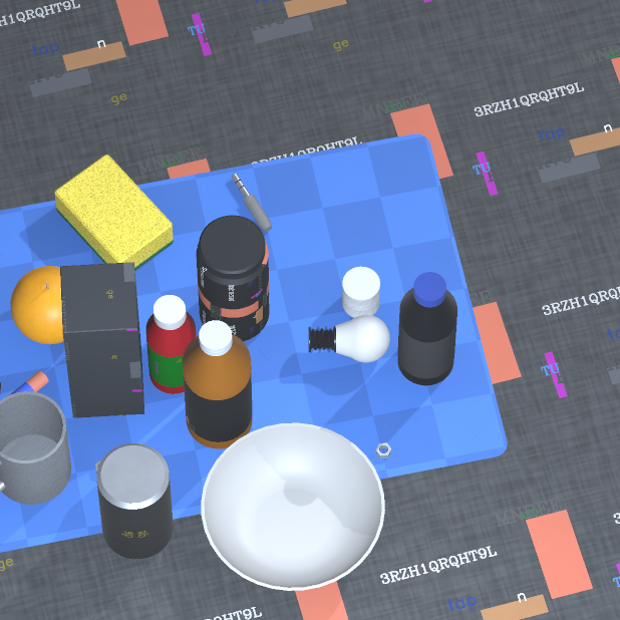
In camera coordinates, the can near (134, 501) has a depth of 12.1 ft.
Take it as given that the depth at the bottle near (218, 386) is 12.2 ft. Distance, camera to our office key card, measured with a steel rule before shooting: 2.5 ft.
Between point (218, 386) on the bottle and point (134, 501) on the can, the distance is 0.4 ft.
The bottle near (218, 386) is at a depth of 12.2 ft.
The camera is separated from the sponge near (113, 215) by 12.8 ft.
